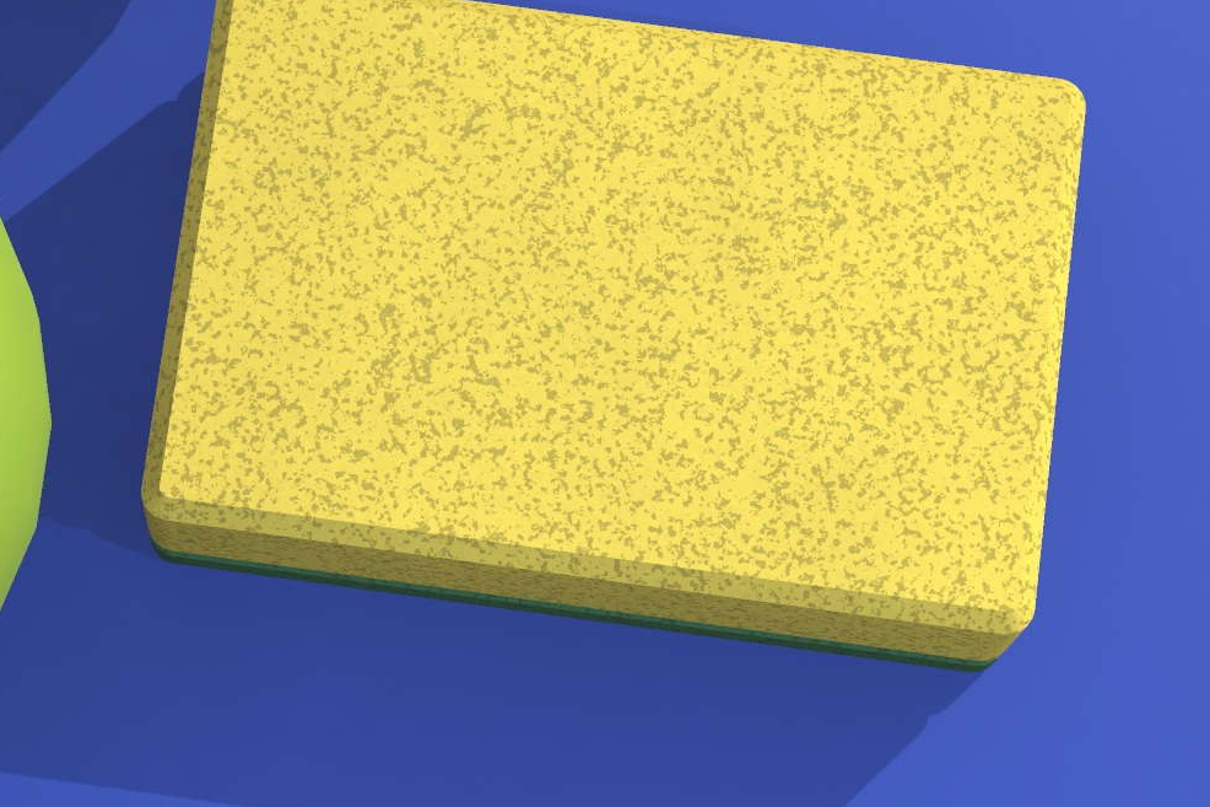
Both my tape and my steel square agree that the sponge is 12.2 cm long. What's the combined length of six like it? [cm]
73.2 cm
